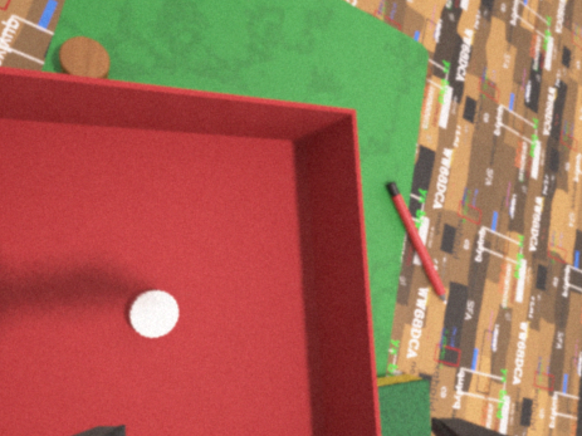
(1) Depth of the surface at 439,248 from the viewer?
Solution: roughly 44.2 cm
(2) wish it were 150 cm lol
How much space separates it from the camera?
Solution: roughly 44.2 cm
